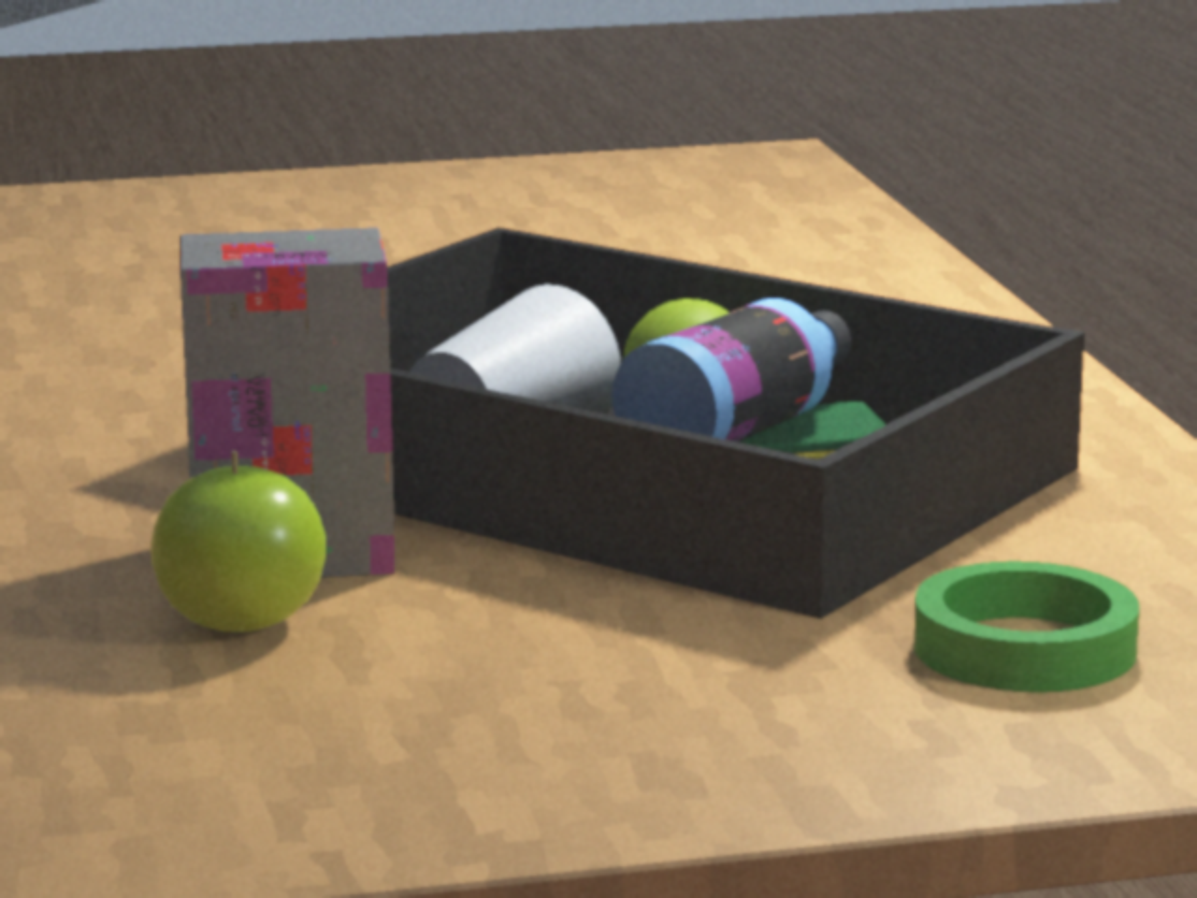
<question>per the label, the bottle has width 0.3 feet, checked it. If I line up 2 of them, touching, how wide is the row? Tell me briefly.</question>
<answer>Going by the figure you gave, it's 0.6 feet.</answer>
